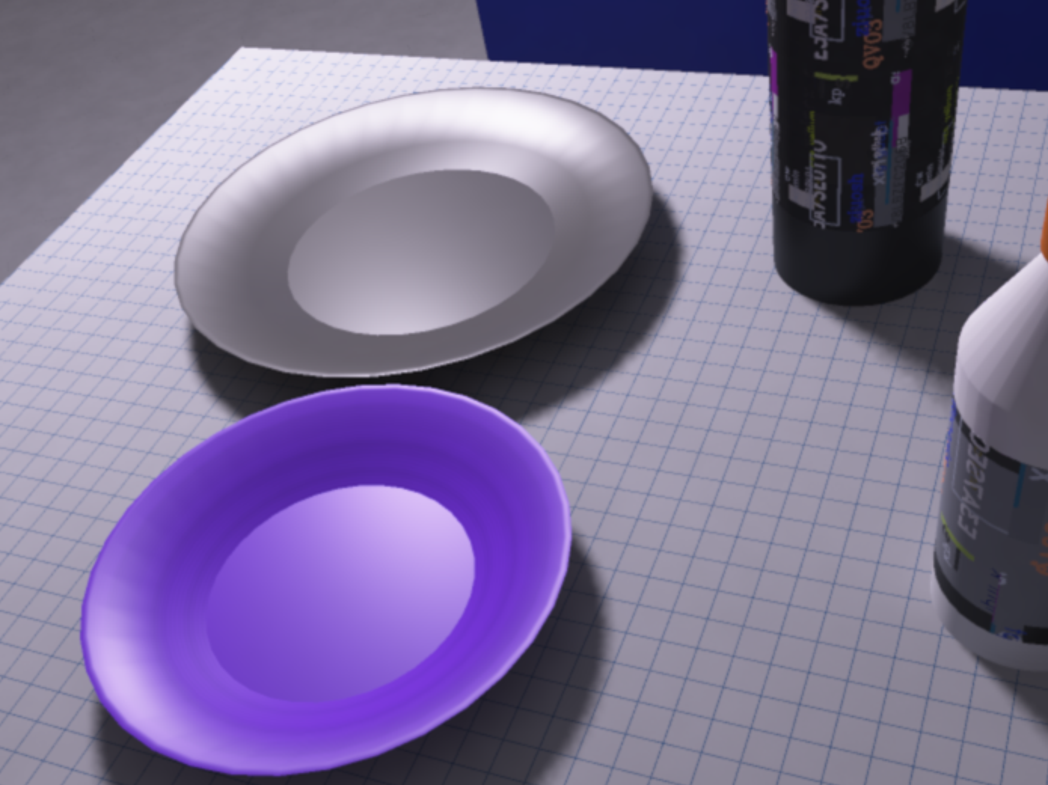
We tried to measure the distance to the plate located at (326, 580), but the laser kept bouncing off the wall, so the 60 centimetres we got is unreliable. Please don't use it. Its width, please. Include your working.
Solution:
Depth ≈ 44.3 cm
Opposite edges: (93, 683), (559, 476)
Size in the image = sqrt((559 - 93)^2 + (683 - 476)^2) = 510 px
Focal length ≈ 1220 px
Physical size = depth * size in the image / focal length = 44.3 * 510 / 1220 = 18.5 cm
